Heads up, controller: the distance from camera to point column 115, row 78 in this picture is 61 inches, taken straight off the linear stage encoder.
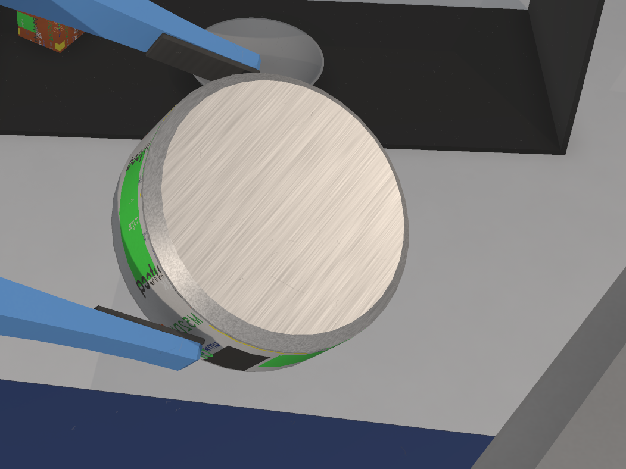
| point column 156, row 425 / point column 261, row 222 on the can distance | 7 inches |
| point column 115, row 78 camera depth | 61 inches |
